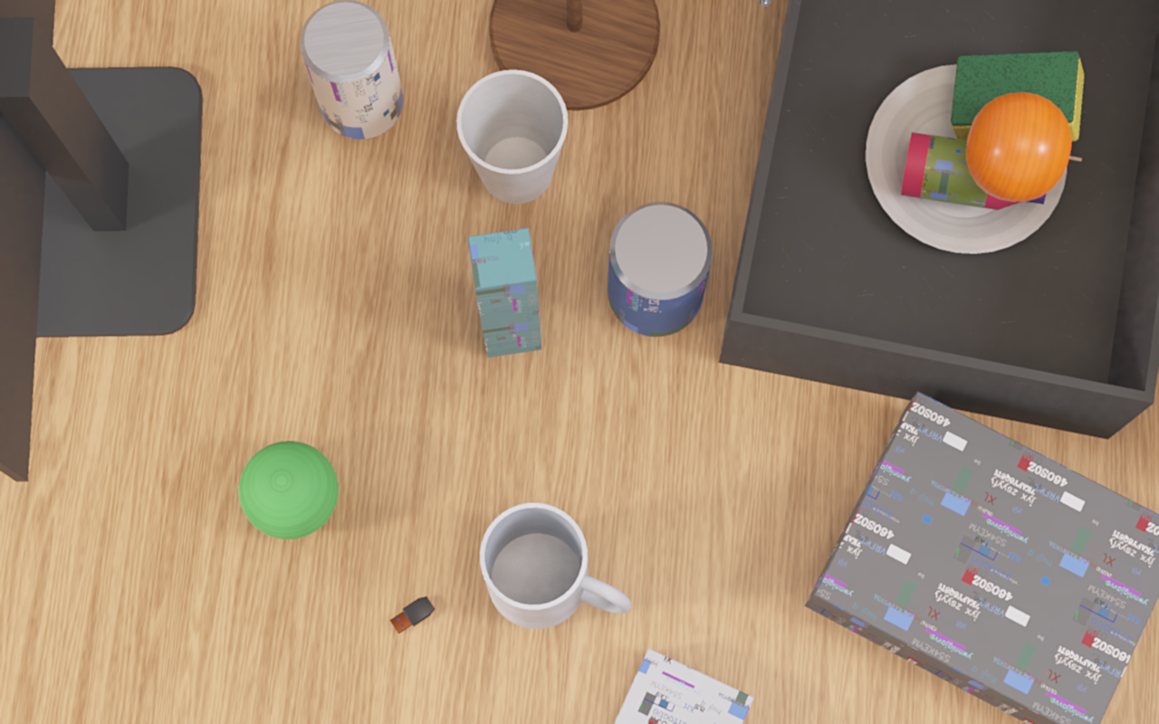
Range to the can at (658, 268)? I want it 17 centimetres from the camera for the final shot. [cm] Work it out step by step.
Actual size ≈ 7.1 cm
Edges: (608, 263), (707, 275)
Apparent size = √((707 − 608)² + (275 − 263)²) = 100 px
Focal length ≈ 1920 px
Distance from the camera = focal length × actual size ÷ apparent size = 1920 × 7.1 ÷ 100 = 136.3 cm
